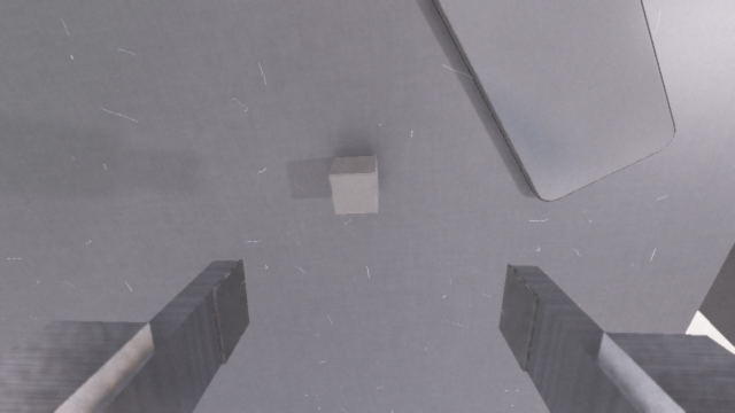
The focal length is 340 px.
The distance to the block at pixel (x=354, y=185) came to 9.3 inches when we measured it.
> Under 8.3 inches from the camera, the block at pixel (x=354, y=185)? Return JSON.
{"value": false}
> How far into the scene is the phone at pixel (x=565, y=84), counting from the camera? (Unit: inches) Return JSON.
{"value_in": 8.5}
